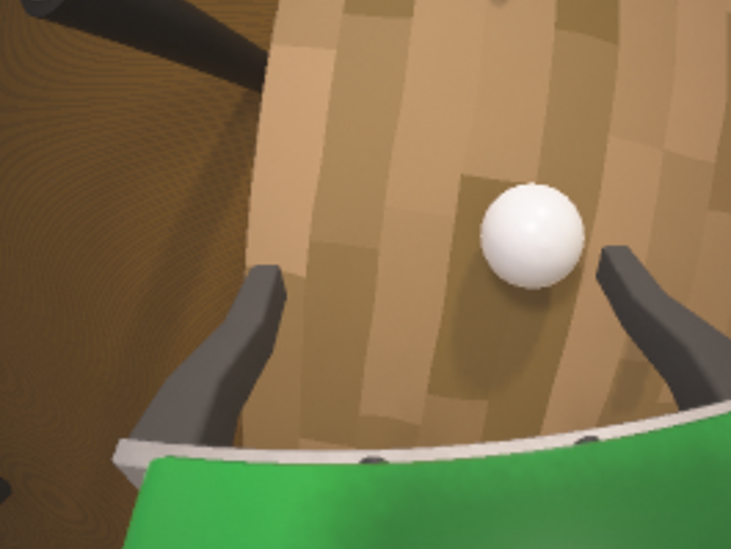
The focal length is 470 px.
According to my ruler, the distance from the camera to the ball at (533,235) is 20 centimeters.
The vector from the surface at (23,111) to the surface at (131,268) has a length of 47 centimeters.
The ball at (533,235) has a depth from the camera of 20 centimeters.
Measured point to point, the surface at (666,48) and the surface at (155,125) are 84 centimeters apart.
